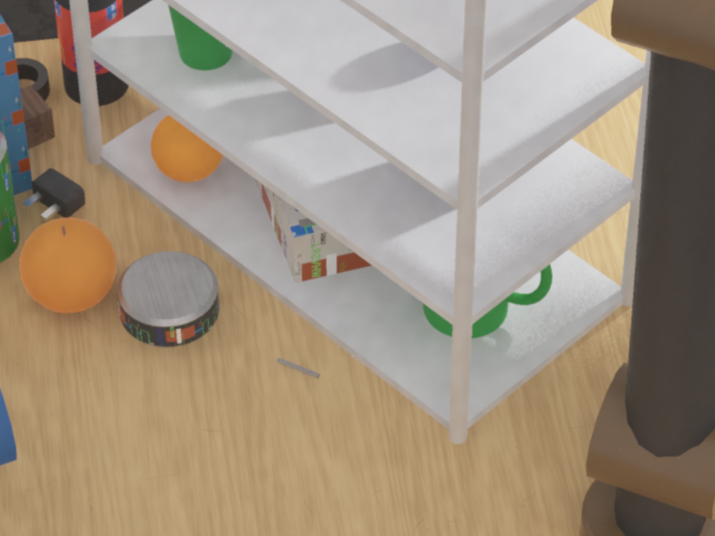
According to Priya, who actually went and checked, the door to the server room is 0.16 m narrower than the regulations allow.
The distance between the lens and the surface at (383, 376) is 2.19 m.
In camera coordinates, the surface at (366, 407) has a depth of 2.17 m.
